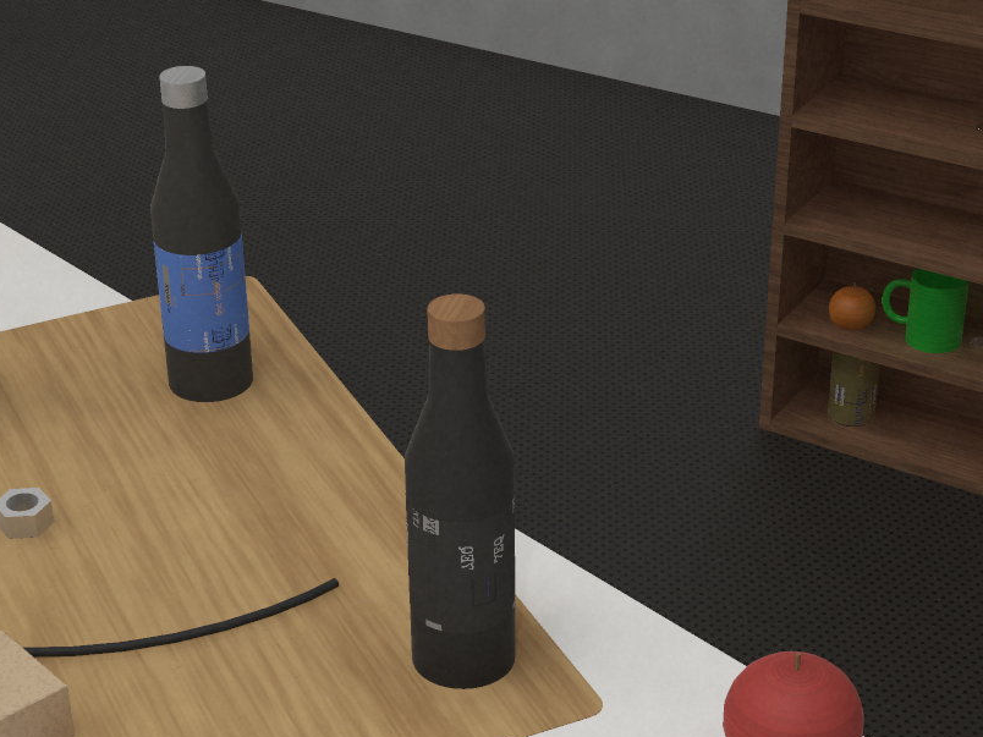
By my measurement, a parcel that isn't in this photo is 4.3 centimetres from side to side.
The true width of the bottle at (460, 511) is 5.8 centimetres.
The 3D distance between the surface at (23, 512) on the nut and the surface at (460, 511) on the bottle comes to 33.8 centimetres.
